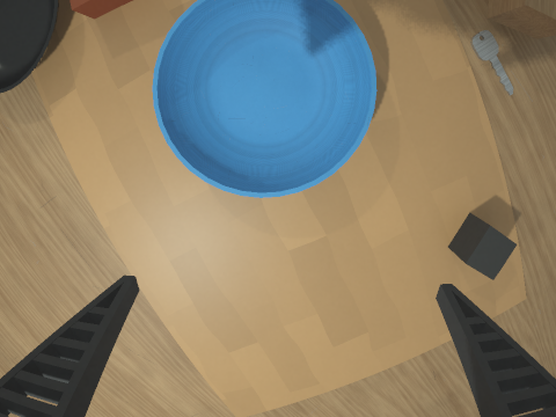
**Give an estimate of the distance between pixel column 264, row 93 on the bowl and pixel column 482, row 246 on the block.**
approximately 7 inches

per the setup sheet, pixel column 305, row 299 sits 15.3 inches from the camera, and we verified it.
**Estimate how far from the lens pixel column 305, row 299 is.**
15.3 inches

